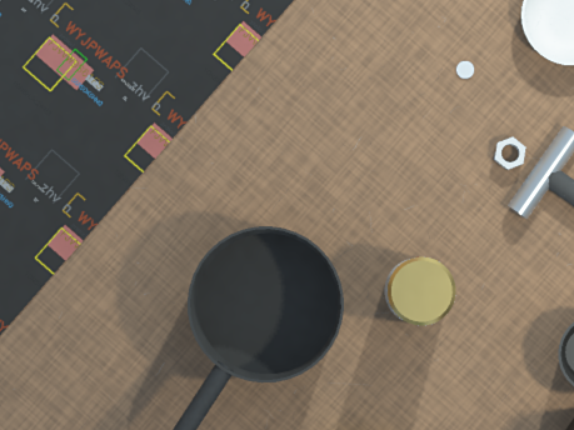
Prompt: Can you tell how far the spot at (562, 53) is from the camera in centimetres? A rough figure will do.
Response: Somewhere near 237 centimetres.

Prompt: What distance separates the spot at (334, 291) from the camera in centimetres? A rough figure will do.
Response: Estimated at 237 centimetres.

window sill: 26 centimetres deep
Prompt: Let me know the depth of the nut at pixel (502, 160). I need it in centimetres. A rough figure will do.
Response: The camera is 236 centimetres from the nut at pixel (502, 160).

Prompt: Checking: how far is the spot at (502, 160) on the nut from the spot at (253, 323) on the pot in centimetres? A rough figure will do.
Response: roughly 33 centimetres

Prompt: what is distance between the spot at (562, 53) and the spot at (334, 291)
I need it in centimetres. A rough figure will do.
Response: 37 centimetres

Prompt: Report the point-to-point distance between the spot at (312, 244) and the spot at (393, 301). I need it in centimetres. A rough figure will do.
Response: ~11 centimetres

